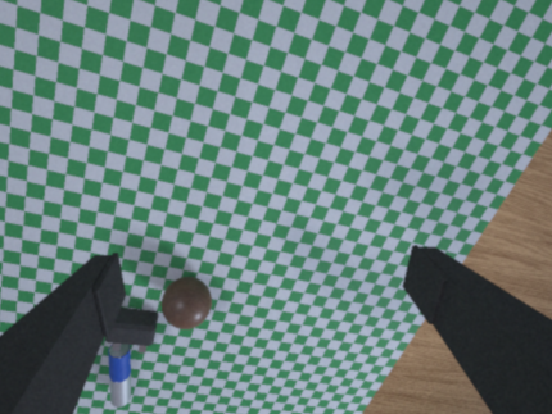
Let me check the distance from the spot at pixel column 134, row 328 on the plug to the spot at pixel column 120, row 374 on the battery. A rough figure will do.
About 6 centimetres.
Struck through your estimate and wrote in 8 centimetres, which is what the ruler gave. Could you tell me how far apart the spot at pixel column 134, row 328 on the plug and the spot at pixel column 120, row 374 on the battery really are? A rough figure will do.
8 centimetres.
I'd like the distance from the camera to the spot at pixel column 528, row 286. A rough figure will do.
About 218 centimetres.
